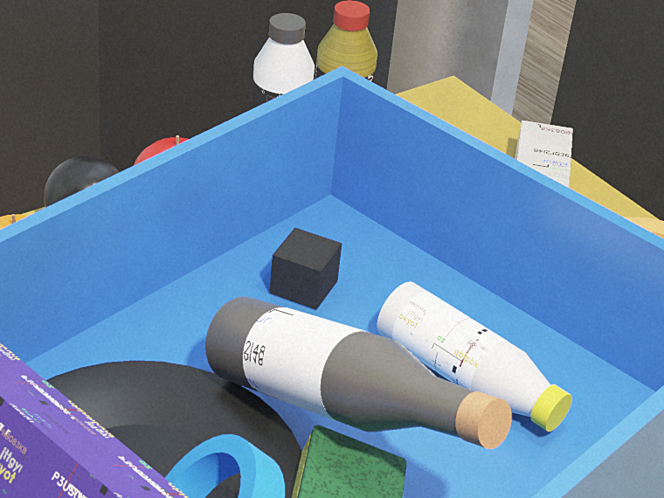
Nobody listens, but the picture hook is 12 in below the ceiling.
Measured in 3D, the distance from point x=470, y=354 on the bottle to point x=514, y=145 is 14 in.
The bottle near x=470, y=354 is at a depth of 40 in.
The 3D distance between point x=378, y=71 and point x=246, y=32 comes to 12 in.
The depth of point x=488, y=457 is 39 in.
